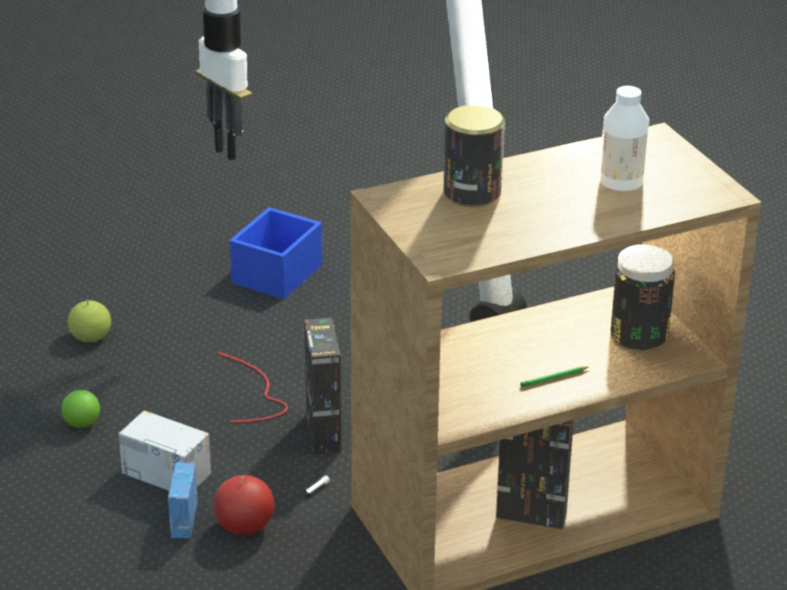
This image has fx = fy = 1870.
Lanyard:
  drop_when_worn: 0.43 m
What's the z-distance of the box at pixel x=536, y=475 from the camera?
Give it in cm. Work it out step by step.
Physical size ≈ 9.9 cm
Endpoints: (498, 469), (569, 474)
Size in the image = √((569 − 498)² + (474 − 469)²) = 71 px
Distance = focal length × physical size / size in the image = 1870 × 9.9 / 71 = 260.7 cm
